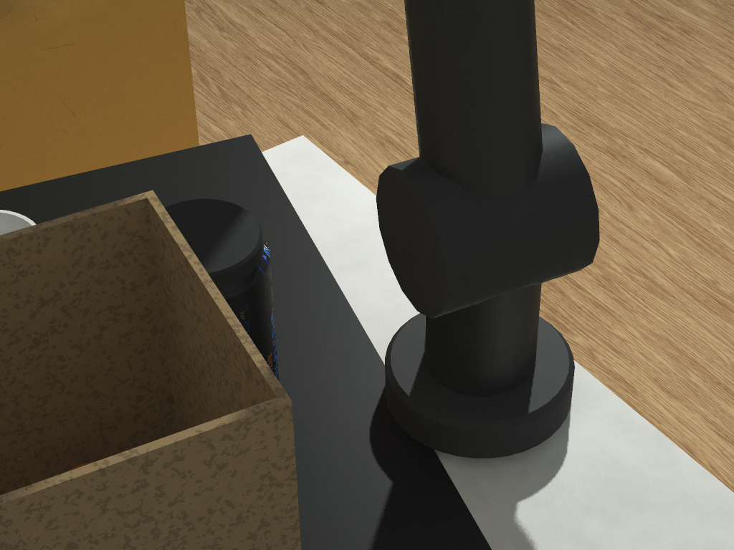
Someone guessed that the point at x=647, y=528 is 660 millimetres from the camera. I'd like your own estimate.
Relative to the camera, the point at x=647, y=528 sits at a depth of 1000 millimetres.
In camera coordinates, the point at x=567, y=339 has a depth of 2366 millimetres.
